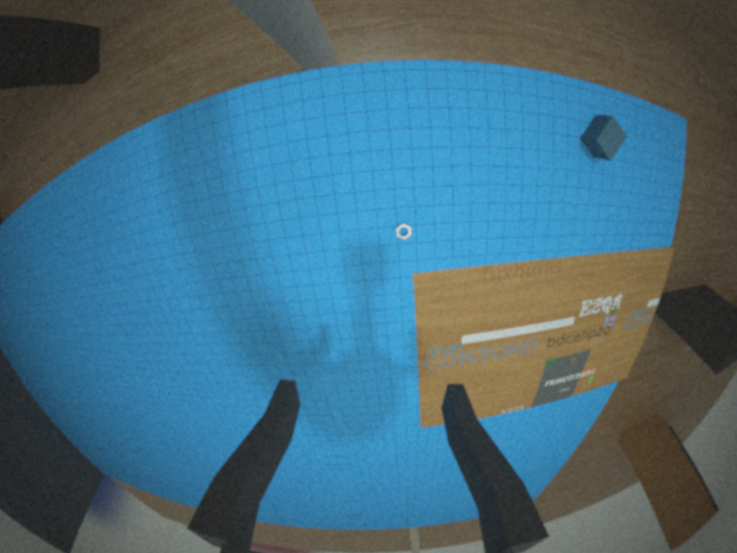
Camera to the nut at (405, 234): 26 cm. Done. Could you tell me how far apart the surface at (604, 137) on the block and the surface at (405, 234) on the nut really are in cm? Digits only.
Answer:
21.5
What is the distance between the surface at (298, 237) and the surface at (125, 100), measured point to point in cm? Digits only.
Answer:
106.5
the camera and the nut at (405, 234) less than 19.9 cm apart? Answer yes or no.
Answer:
no
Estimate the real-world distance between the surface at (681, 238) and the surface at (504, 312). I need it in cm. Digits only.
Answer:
148.9
